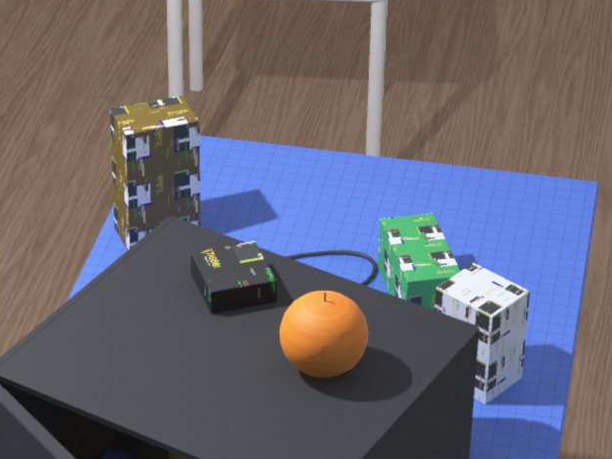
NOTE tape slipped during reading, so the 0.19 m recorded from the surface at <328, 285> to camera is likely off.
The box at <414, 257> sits 2.51 m from the camera.
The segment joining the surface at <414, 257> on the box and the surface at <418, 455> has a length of 0.45 m.
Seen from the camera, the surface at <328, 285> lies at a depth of 2.2 m.
